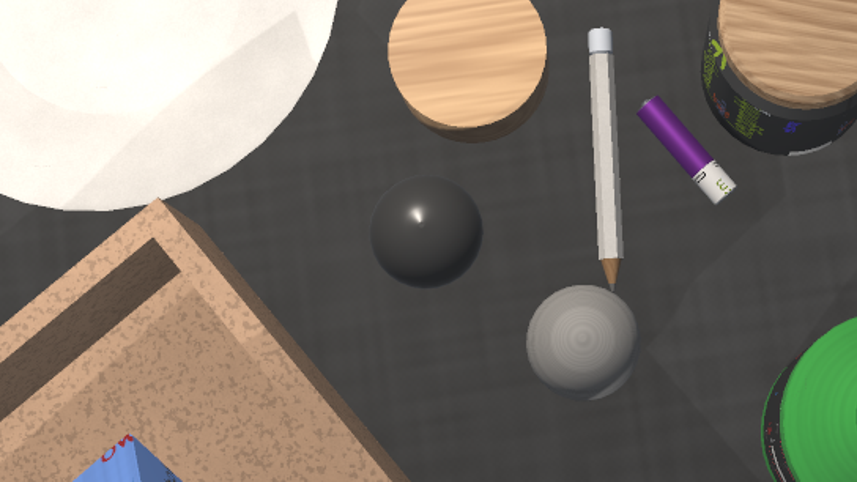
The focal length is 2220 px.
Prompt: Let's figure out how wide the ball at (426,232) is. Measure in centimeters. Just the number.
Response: 3.8

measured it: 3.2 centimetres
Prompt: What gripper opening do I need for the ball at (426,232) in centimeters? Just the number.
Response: 3.2

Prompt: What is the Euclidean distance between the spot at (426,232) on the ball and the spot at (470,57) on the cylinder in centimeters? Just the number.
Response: 5.3

